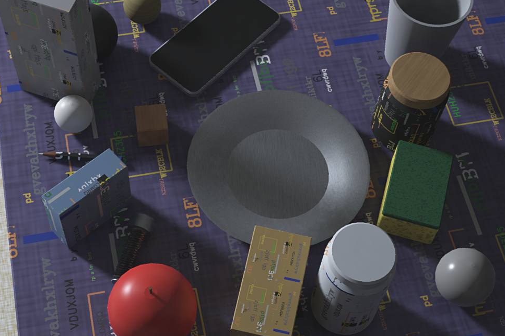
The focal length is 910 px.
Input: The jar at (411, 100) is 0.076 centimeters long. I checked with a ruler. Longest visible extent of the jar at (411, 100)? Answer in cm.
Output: That 0.076 centimeters doesn't fit this picture. I'd estimate 9.5 centimeters.
